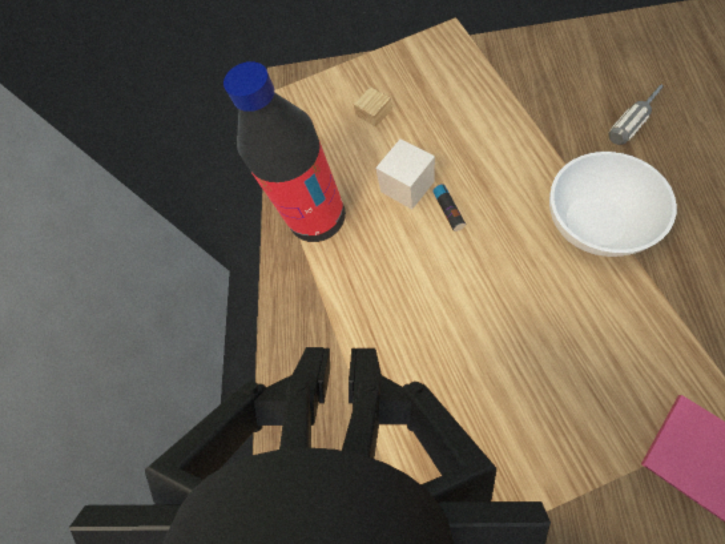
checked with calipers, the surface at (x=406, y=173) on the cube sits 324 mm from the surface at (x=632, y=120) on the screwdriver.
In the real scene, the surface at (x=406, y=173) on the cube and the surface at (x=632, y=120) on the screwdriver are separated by 324 mm, point to point.
